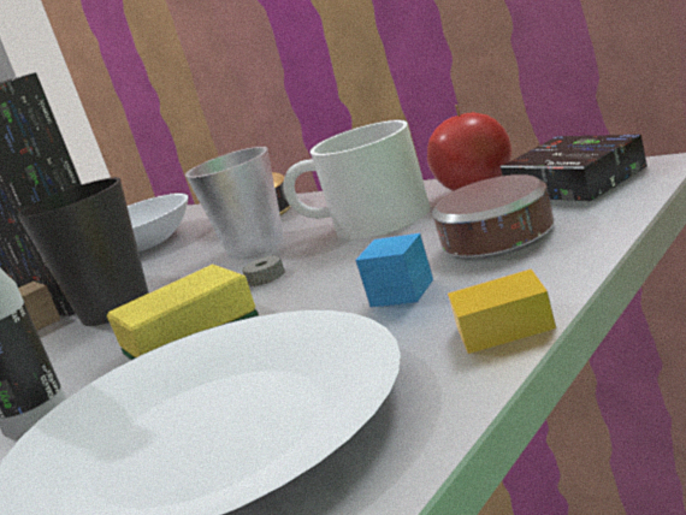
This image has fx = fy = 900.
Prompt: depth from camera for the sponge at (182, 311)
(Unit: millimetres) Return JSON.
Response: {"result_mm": 634}

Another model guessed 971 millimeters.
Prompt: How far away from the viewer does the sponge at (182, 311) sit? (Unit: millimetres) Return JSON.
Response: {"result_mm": 634}

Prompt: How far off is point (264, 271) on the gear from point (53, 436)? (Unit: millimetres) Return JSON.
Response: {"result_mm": 241}

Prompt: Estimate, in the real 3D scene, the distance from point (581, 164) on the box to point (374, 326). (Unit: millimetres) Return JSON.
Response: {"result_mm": 248}

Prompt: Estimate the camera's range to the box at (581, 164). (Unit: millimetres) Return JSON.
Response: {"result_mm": 684}

